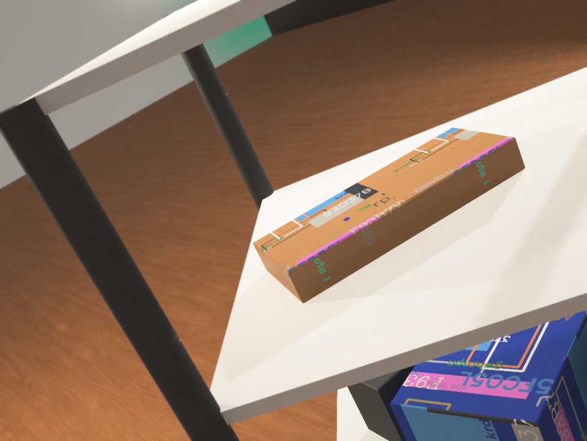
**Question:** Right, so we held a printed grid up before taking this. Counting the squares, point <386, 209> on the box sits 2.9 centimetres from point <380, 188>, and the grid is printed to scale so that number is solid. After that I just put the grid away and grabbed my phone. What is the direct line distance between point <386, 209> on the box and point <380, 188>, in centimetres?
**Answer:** 2.9 centimetres

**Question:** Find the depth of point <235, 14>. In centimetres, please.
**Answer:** 20.6 centimetres

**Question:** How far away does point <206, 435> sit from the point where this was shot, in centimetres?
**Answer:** 26.1 centimetres

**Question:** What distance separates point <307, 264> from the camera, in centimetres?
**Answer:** 31.1 centimetres

